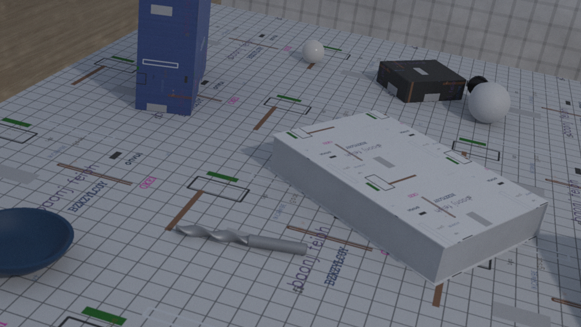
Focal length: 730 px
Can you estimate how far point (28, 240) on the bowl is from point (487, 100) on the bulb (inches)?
20.6
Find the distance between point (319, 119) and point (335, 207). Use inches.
7.8
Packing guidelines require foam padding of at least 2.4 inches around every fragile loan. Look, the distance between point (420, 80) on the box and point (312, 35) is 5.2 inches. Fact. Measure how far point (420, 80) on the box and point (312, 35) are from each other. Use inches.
5.2
